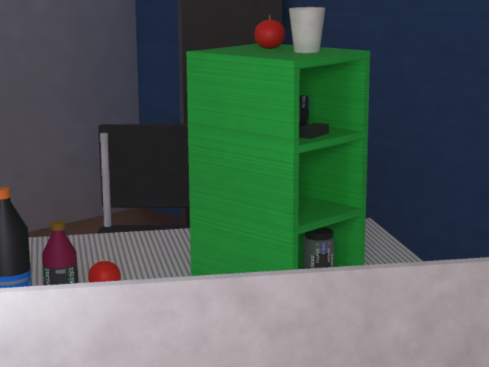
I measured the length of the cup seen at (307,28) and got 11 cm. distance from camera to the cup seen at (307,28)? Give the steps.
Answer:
Actual size = 11.0 cm (given)
Endpoints: (307, 7), (307, 52)
Size in pixels = 52 - 7 = 45 px
Focal length ≈ 1020 px
Distance from the camera = focal length * actual size / size in pixels = 1020 * 11.0 / 45 = 249.3 cm
